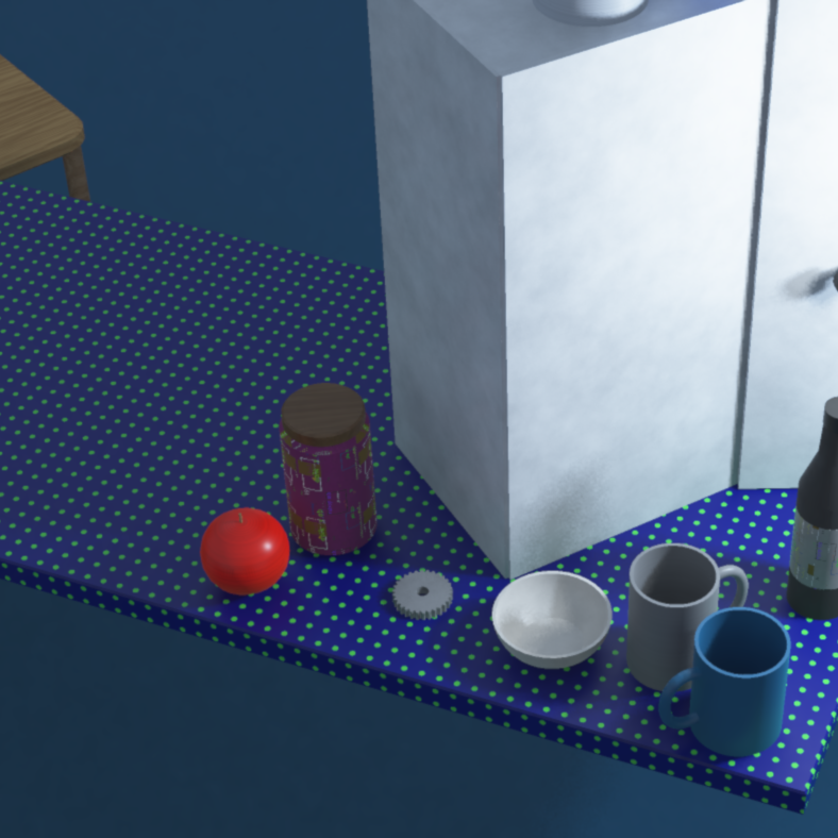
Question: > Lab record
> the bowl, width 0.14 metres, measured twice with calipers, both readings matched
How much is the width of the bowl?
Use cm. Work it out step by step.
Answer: True size = 14.0 cm (from the question)
So the width is 14.0 cm.
